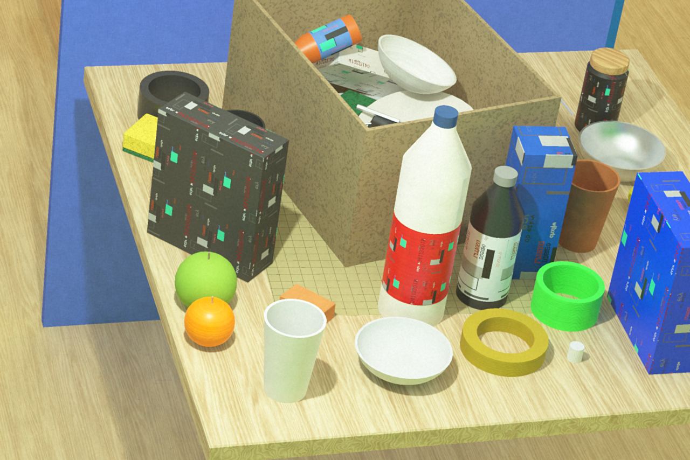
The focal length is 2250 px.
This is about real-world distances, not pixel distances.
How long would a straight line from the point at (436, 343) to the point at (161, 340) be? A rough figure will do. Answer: around 1 metre
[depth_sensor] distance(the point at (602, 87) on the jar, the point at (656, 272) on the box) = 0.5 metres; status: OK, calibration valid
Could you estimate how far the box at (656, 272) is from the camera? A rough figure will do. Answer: around 2.8 metres
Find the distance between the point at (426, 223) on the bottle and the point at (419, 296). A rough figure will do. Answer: around 0.1 metres
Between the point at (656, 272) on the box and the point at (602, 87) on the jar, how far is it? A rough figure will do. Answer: 0.5 metres
